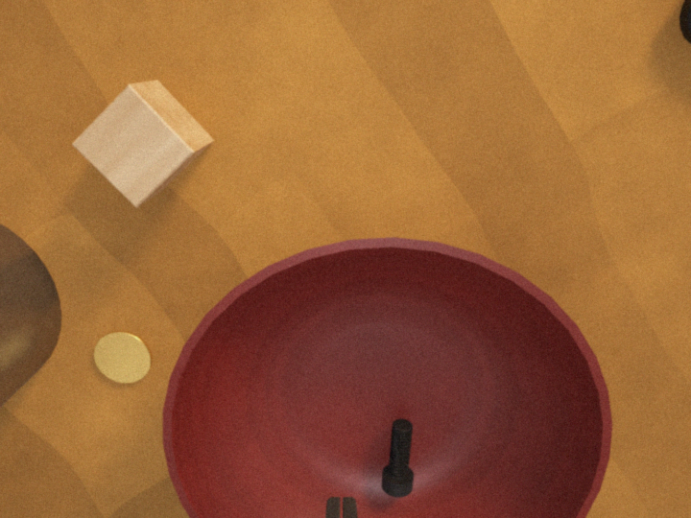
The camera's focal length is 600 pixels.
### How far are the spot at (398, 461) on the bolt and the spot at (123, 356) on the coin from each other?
Measured point to point, the spot at (398, 461) on the bolt and the spot at (123, 356) on the coin are 4.5 inches apart.

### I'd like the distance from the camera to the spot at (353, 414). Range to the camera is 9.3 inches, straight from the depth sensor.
The depth at the spot at (353, 414) is 9.3 inches.

